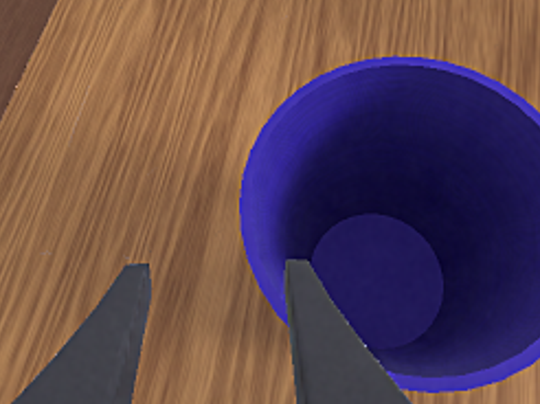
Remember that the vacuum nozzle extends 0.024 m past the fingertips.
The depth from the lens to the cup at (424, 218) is 0.233 m.
